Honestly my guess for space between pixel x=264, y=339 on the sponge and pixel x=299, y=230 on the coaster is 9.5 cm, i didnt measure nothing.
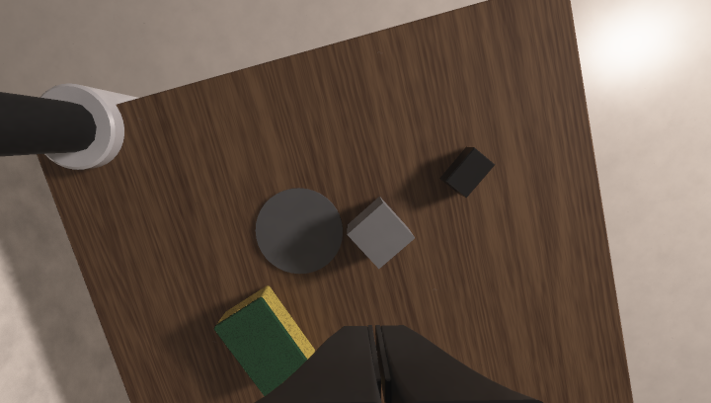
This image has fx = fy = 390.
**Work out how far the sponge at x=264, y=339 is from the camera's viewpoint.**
~41.6 cm.

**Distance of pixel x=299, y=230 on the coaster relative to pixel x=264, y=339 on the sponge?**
~12.4 cm.

